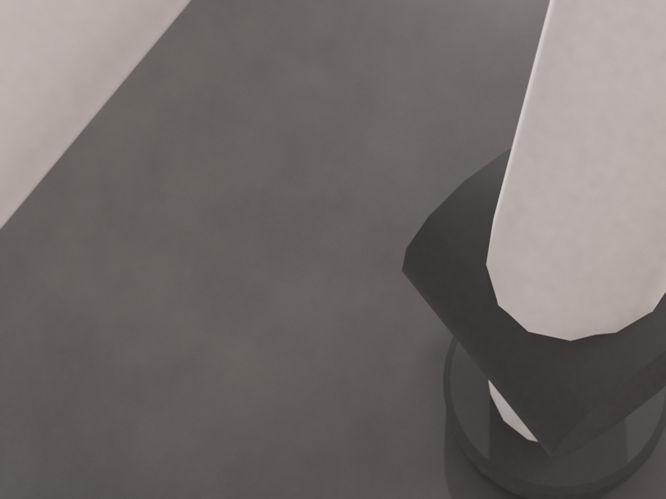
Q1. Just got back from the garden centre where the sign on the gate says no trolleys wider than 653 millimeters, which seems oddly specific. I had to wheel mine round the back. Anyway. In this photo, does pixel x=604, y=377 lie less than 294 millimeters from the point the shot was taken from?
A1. No

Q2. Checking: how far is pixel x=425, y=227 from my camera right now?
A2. 484 millimeters

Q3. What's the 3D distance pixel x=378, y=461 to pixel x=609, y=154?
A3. 371 millimeters

